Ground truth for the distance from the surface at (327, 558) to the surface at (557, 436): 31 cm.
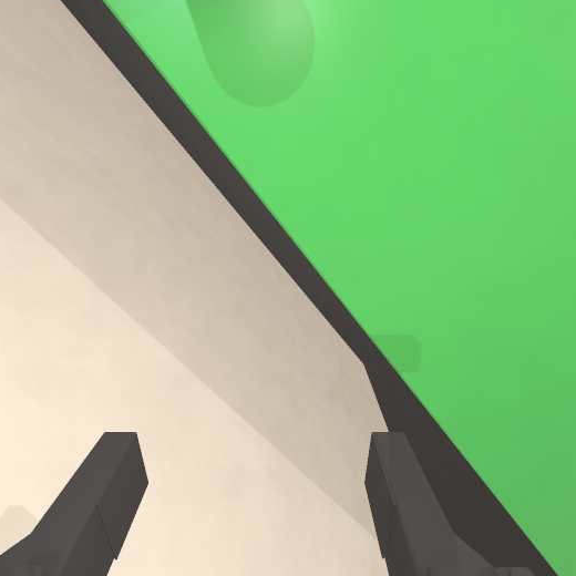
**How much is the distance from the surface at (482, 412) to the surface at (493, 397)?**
2.1 cm

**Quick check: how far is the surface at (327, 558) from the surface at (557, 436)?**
31 cm

